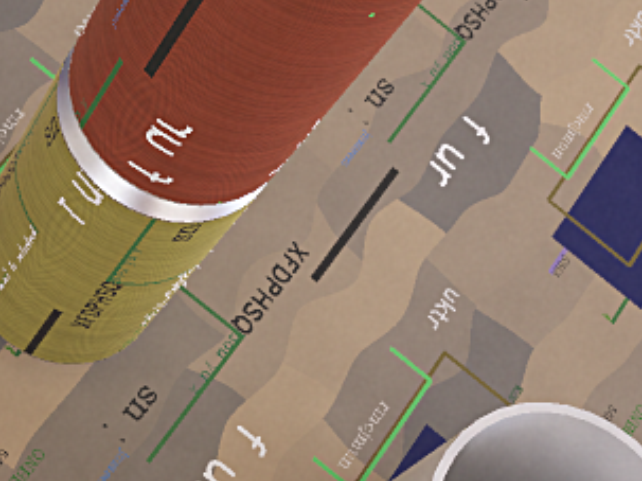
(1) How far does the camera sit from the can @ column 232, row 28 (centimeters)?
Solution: 46.1 cm
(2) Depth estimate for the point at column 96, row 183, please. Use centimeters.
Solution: 53.7 cm
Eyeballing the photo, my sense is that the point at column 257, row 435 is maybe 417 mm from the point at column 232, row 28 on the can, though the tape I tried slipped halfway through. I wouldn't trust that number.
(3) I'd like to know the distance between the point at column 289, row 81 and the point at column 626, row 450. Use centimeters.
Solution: 18.3 cm
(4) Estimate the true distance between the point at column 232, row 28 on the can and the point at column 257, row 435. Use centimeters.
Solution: 22.7 cm
